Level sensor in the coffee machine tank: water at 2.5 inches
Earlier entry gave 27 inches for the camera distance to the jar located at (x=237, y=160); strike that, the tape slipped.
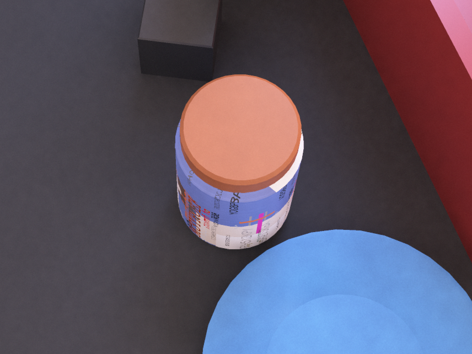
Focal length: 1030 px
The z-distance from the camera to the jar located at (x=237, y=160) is 21.3 inches.
